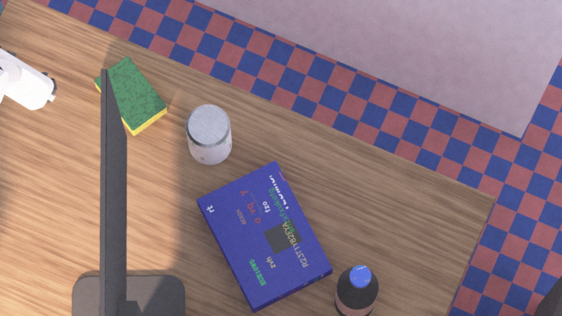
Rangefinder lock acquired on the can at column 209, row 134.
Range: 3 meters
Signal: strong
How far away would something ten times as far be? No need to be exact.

Going by the figure you gave, it's 30 meters.

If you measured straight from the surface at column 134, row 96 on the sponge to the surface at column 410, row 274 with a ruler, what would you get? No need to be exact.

Straight line: 0.5 meters.

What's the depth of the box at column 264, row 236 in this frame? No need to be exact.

The camera is 3 meters from the box at column 264, row 236.

